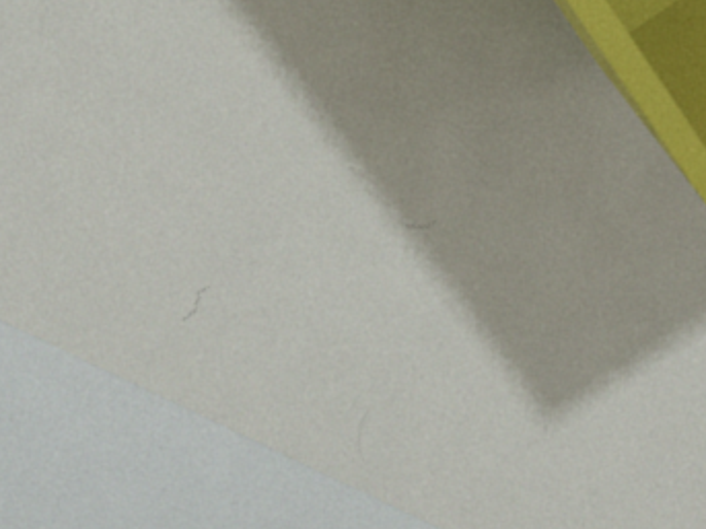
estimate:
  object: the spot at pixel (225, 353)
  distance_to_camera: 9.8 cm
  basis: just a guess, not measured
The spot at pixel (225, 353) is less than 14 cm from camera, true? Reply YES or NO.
NO
